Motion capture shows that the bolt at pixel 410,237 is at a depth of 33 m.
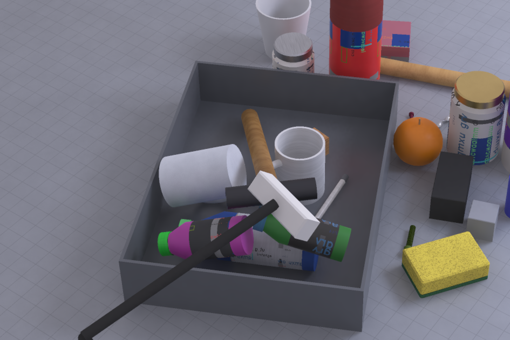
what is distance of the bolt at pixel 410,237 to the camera It looks closer to 1.59 m, so I'd double-check that 33 m.
